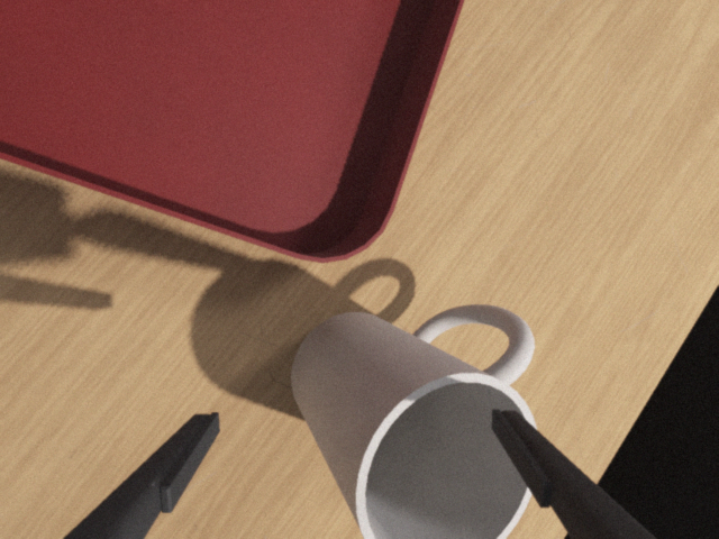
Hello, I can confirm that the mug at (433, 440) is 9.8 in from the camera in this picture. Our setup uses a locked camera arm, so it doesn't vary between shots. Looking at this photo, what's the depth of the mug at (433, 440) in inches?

9.8

